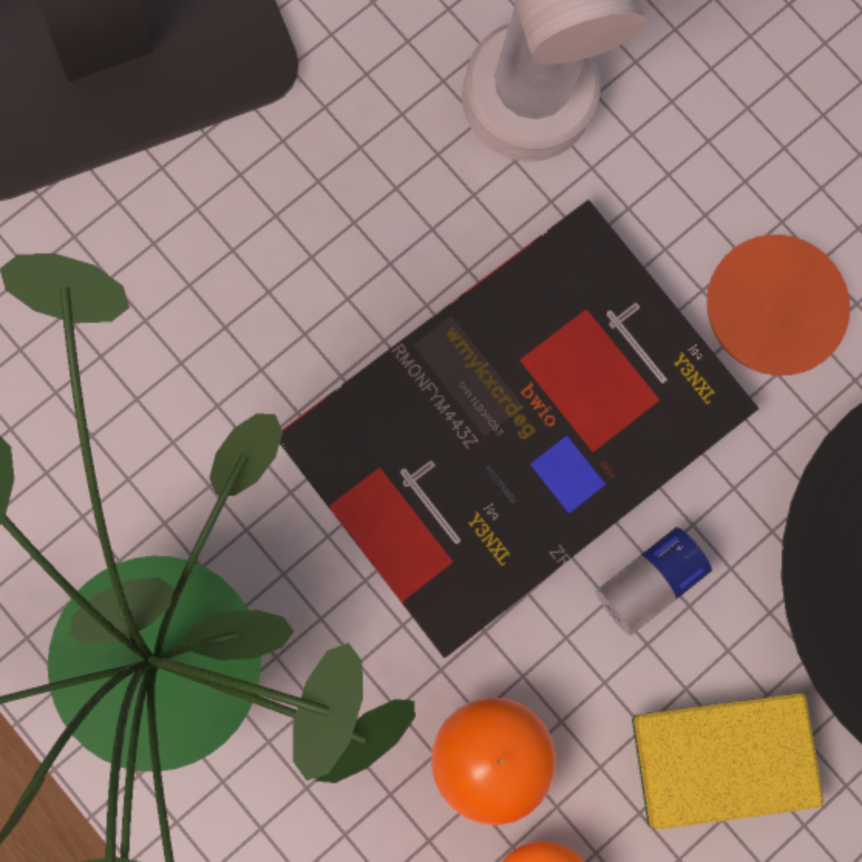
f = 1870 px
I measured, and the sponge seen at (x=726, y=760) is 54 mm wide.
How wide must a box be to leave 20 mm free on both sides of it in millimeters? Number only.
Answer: 94
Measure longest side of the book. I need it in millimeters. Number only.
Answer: 202
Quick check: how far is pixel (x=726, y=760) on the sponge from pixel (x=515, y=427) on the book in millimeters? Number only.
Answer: 190
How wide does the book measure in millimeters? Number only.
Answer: 137
